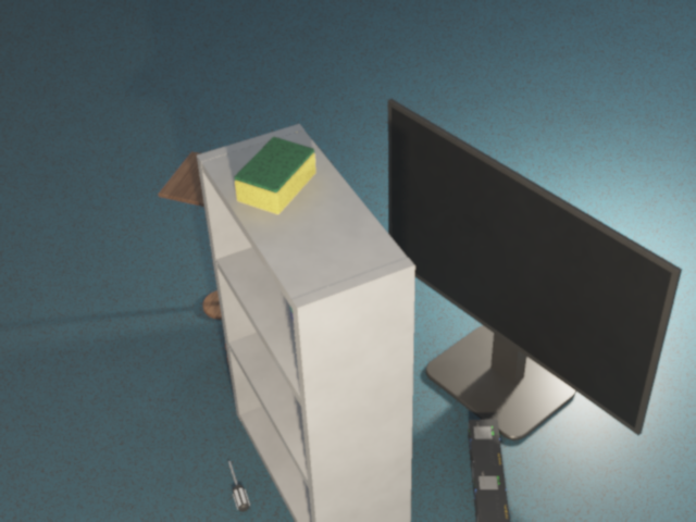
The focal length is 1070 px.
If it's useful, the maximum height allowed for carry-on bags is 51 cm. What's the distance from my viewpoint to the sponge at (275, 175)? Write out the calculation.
Real span ≈ 10.5 cm
Edges: (249, 203), (302, 144)
Span in the image = sqrt((302 - 249)^2 + (203 - 144)^2) = 79 px
Depth = focal length * real span / span in the image = 1070 * 10.5 / 79 = 142.2 cm
